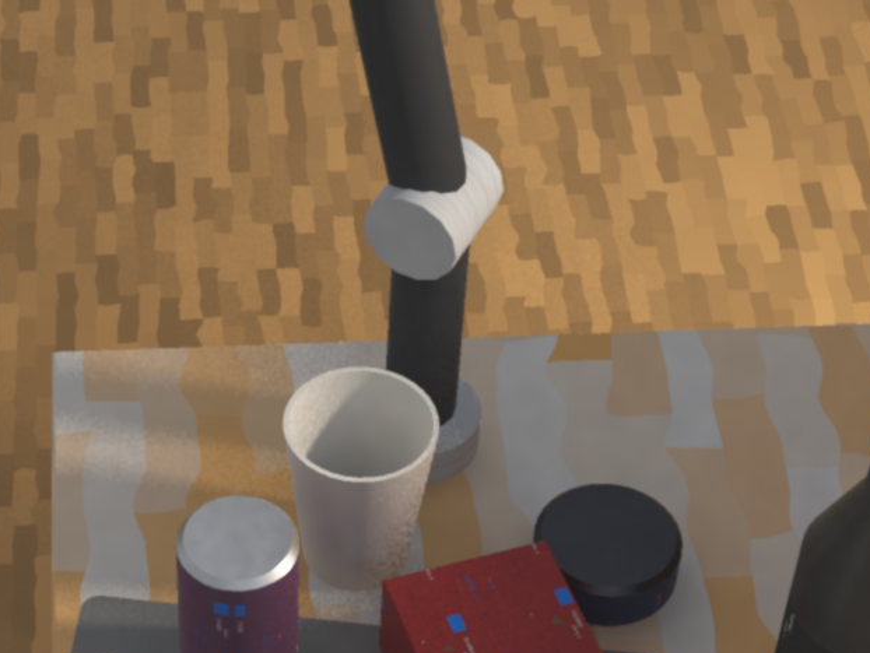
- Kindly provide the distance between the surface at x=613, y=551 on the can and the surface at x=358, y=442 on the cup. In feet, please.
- Just about 0.5 feet.
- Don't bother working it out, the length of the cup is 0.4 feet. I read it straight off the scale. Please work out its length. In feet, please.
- 0.4 feet.
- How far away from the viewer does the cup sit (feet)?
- It's 4.8 feet away.
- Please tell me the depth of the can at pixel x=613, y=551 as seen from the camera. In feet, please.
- Depth: 4.8 feet.
